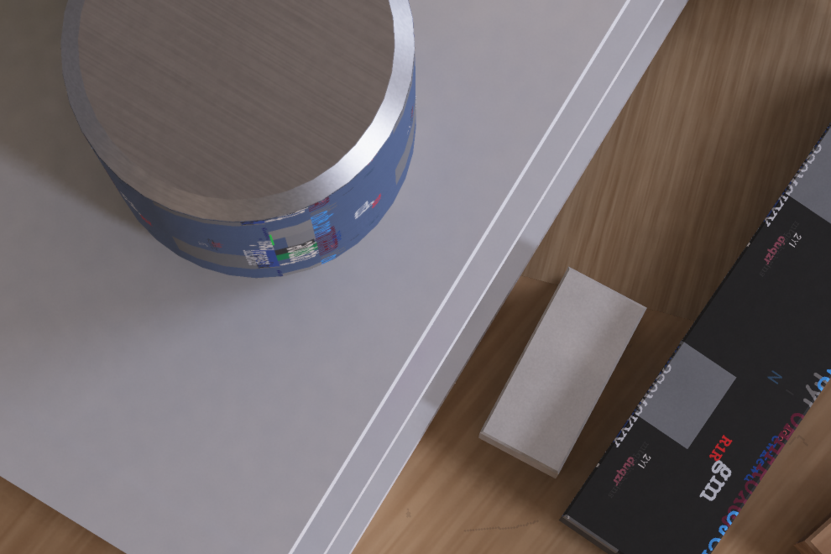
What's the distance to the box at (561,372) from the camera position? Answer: 1.146 metres
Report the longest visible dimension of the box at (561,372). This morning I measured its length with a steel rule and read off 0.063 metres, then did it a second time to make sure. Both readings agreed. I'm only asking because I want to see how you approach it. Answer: 0.063 metres
